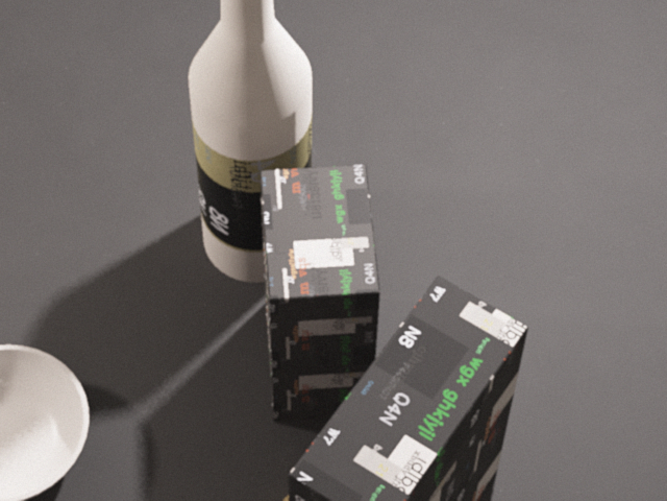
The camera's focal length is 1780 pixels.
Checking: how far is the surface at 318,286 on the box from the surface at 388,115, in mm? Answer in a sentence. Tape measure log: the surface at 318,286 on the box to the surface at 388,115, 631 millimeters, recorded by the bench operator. The Euclidean distance from the surface at 318,286 on the box to the surface at 388,115 measures 631 millimeters.
